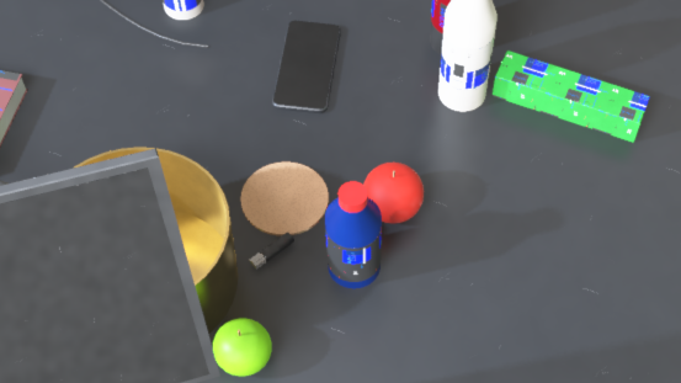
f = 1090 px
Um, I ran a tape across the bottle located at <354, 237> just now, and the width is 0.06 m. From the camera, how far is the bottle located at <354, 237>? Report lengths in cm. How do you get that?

Actual size = 6.0 cm (from the question)
Opposite edges: (326, 234), (381, 234)
Size in pixels = 381 - 326 = 55 px
Distance from the camera = focal length * actual size / size in pixels = 1090 * 6.0 / 55 = 118.9 cm
